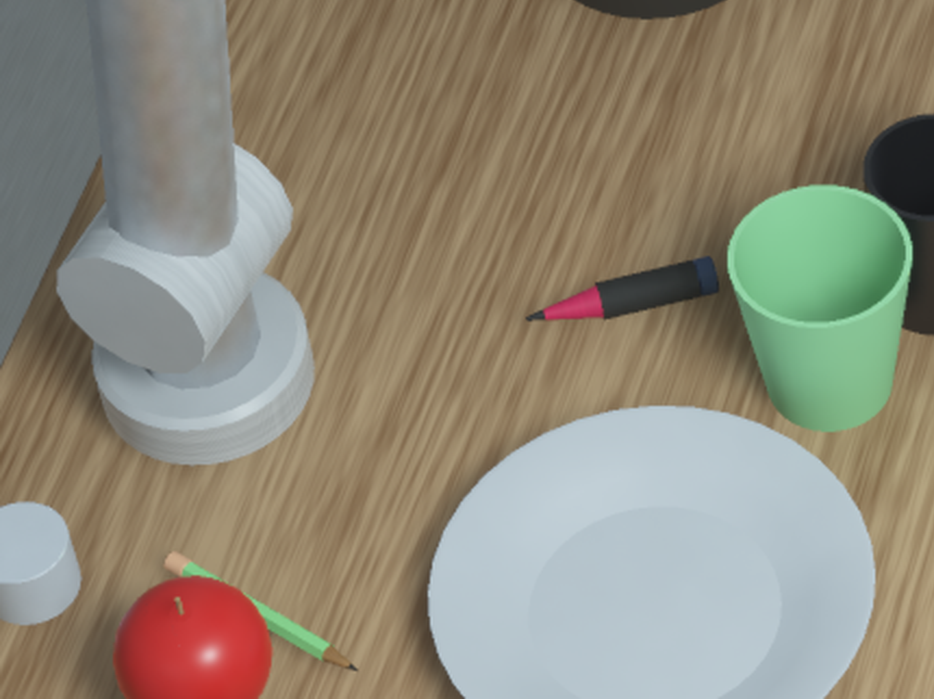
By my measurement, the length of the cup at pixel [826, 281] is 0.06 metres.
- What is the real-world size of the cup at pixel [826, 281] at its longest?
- Along its longest axis, the cup at pixel [826, 281] measures 0.06 metres.
